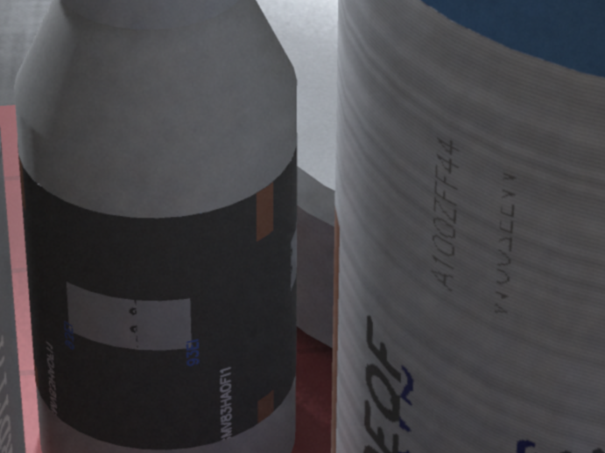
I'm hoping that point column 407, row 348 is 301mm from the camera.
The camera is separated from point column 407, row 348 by 279mm.
